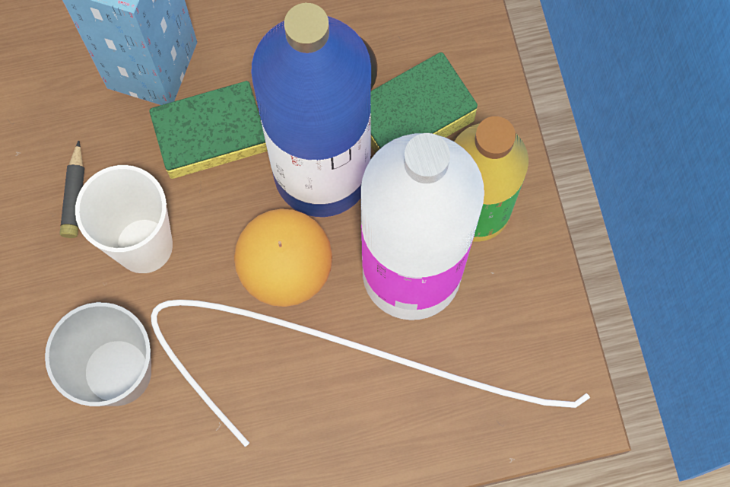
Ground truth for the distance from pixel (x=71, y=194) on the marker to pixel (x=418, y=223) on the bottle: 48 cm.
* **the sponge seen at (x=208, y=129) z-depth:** 140.9 cm
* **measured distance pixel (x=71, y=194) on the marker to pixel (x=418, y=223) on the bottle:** 48 cm
